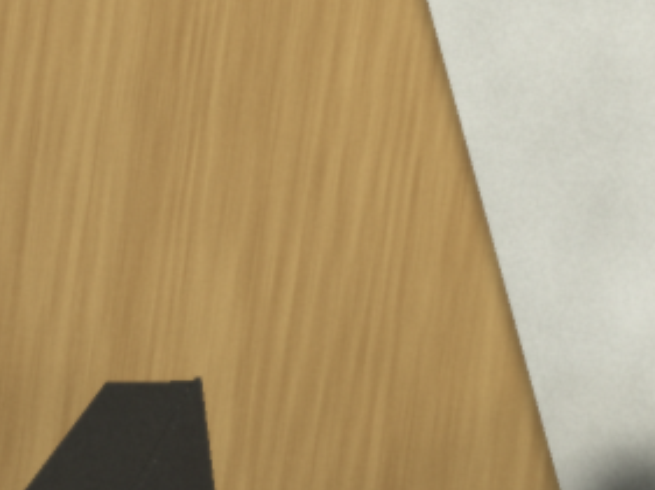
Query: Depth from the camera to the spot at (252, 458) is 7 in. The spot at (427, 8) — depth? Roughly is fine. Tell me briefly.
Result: 7 in.
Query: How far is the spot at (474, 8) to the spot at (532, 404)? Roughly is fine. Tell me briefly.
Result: It comes to 3 in.
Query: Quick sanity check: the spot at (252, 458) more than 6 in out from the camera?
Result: Yes.
